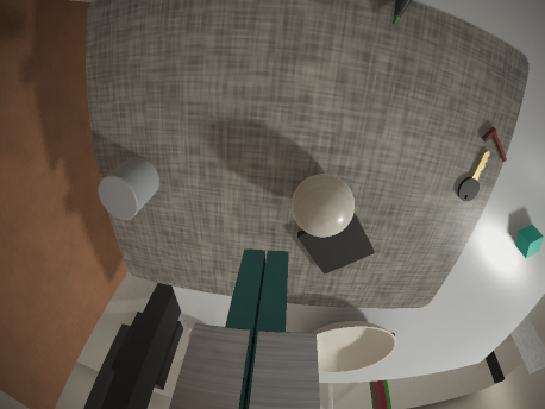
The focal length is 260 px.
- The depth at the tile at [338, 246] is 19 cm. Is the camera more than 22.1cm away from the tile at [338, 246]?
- No.
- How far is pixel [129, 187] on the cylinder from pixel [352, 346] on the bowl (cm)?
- ~29.1cm.
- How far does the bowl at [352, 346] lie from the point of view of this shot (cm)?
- ~27.3cm.
